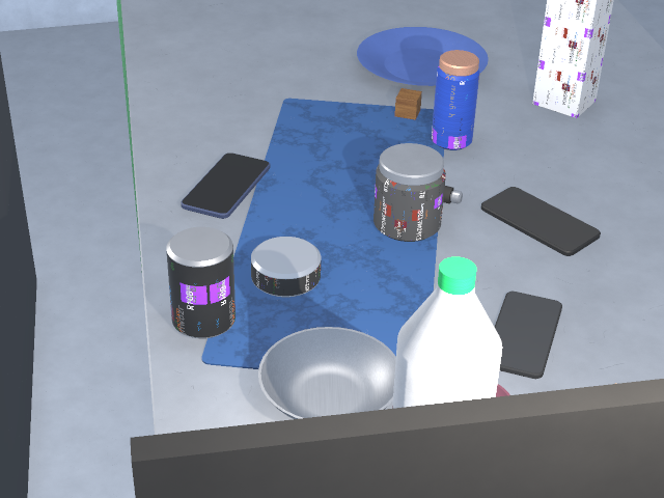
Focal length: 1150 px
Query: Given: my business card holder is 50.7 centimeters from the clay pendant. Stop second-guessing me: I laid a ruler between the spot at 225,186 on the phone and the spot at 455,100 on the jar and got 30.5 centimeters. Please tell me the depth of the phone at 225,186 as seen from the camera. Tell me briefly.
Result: The camera is 138.2 centimeters from the phone at 225,186.
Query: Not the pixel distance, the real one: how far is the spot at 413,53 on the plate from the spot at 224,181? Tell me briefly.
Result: I get 44.3 centimeters.
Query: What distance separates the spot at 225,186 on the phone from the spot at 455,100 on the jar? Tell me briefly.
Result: 30.5 centimeters
